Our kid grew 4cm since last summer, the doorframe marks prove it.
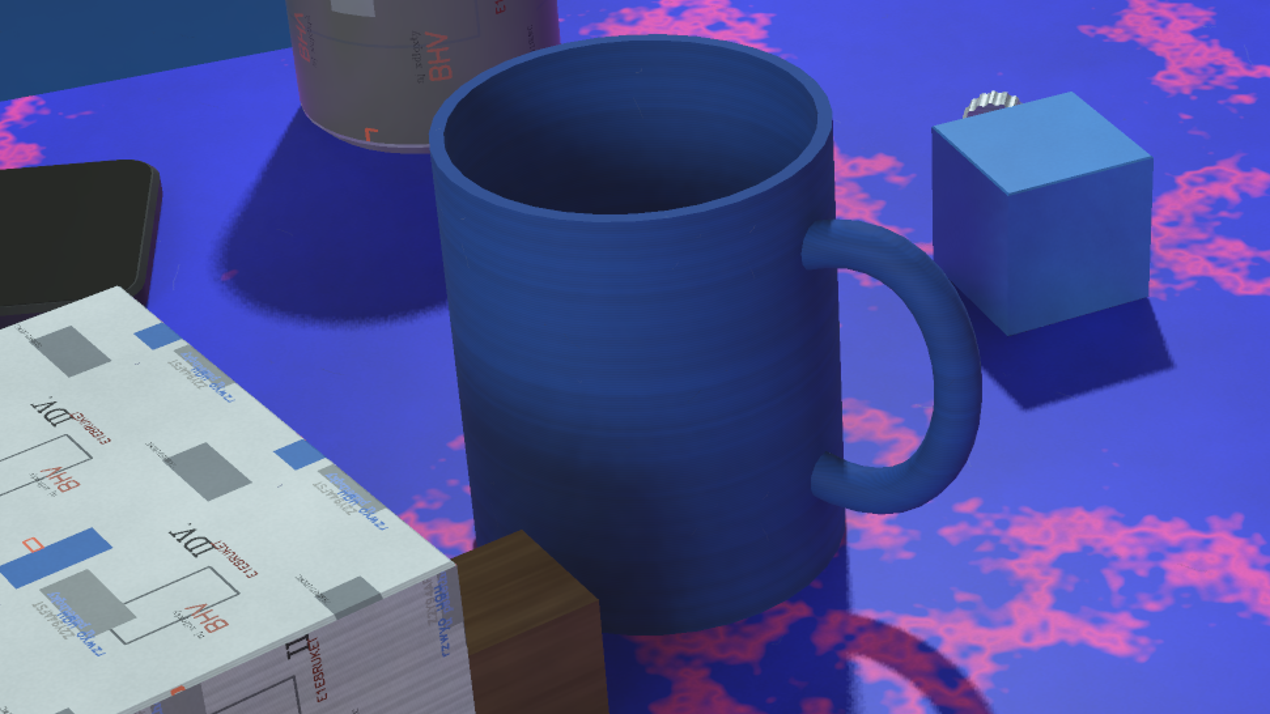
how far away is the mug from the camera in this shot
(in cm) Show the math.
True span ≈ 10.6 cm
Opposite edges: (455, 357), (959, 297)
Span in the image = √((959 − 455)² + (357 − 297)²) = 508 px
Focal length ≈ 2910 px
Depth = focal length × true span ÷ span in the image = 2910 × 10.6 ÷ 508 = 60.7 cm
